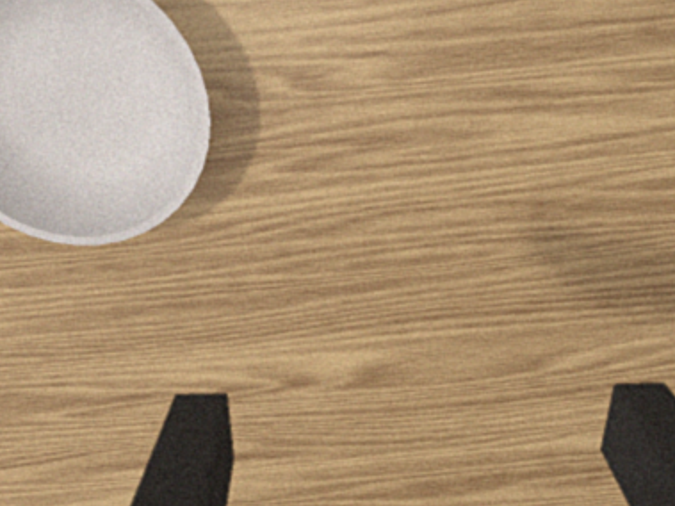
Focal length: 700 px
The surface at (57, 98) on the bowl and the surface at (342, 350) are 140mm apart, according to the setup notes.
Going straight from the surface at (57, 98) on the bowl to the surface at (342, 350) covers 140mm.
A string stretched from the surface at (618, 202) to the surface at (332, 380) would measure 132mm.
